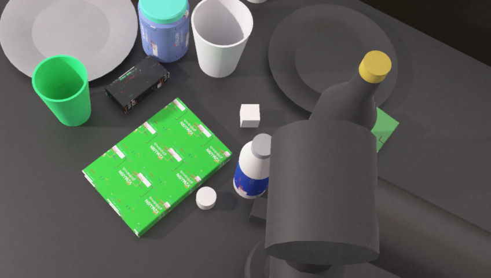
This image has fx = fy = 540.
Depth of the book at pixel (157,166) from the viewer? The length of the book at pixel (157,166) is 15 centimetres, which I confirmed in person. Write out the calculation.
Physical size = 15.0 cm (from the question)
Edge pixels: (110, 204), (203, 124)
Size in pixels = √((203 − 110)² + (204 − 124)²) = 123 px
Distance = focal length × physical size ÷ size in pixels = 540 × 15.0 ÷ 123 = 65.9 cm
